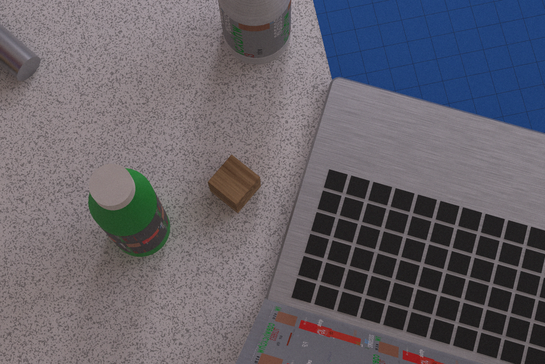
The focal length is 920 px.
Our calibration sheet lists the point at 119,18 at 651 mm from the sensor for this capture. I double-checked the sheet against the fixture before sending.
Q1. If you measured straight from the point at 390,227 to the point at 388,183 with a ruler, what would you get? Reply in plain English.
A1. Straight line: 30 mm.

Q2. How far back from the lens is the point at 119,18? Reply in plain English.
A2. It's 651 mm away.

